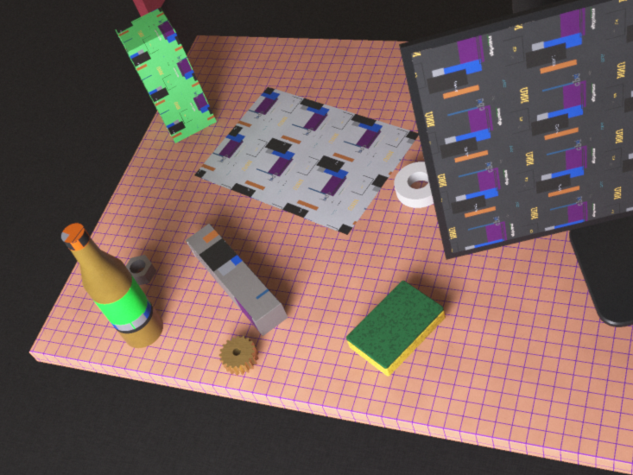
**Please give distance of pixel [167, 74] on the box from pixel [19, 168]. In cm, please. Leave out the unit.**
123.5

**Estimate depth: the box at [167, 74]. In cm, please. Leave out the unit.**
143.2

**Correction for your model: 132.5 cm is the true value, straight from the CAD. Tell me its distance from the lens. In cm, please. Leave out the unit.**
132.5

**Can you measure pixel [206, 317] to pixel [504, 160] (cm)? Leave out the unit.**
47

